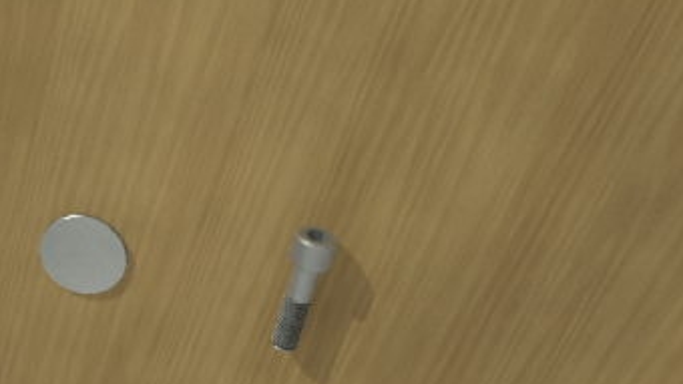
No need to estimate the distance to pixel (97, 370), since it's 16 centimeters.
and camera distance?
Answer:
16 centimeters
